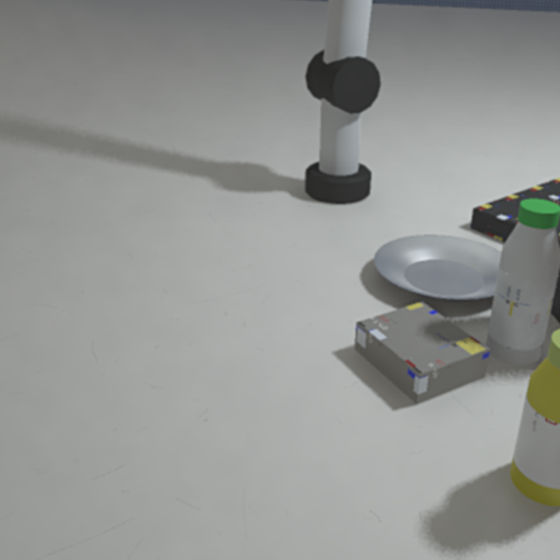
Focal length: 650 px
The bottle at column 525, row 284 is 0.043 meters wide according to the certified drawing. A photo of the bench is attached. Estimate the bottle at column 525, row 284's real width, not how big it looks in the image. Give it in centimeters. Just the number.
4.3

